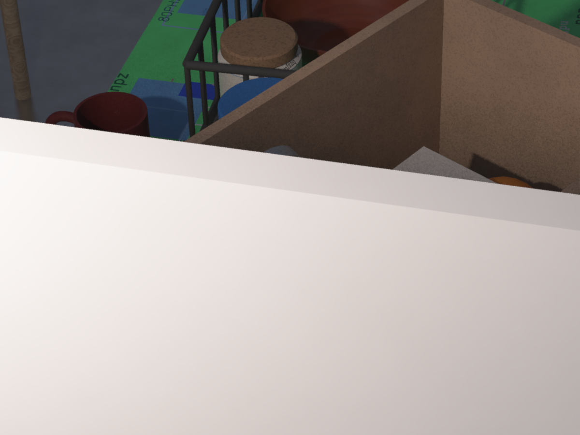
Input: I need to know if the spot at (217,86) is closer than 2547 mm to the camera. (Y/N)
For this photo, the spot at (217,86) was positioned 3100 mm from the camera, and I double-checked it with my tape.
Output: N
